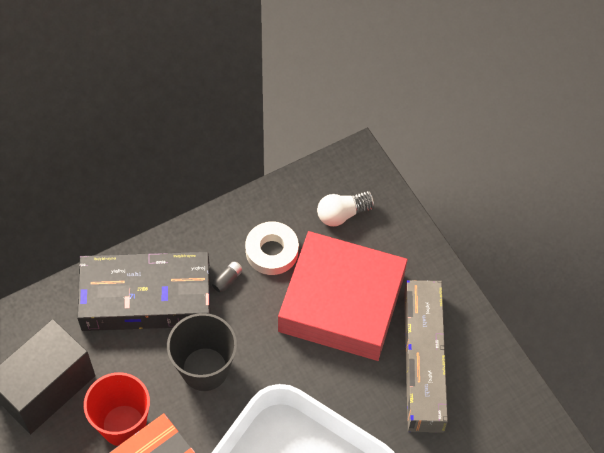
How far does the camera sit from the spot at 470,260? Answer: 253 cm
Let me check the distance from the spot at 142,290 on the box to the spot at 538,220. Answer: 121 cm
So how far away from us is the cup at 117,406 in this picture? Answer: 154 cm
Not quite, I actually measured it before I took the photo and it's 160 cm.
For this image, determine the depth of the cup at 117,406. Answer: 160 cm
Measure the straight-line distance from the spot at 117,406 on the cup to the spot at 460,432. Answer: 44 cm
